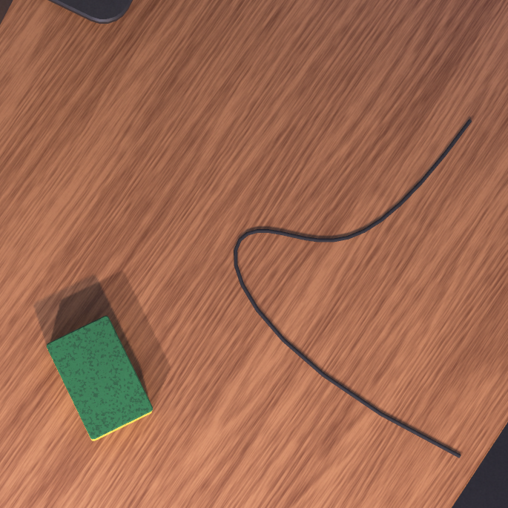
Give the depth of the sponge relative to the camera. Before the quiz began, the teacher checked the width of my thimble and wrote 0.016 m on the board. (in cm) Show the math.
Physical size ≈ 9.4 cm
Edge pixels: (76, 329), (123, 426)
Size in pixels = √((123 − 76)² + (426 − 329)²) = 108 px
Focal length ≈ 1720 px
Distance from the camera = focal length × physical size ÷ size in pixels = 1720 × 9.4 ÷ 108 = 149.7 cm
